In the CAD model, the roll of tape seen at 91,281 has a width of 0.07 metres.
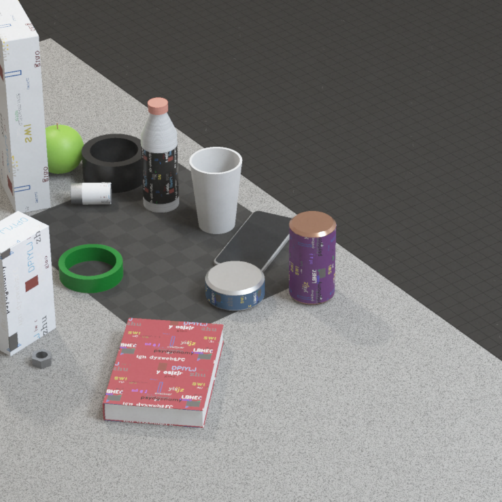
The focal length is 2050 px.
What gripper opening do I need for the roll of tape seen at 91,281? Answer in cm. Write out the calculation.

Actual span = 7.0 cm (from the question)
So the width is 7.0 cm.
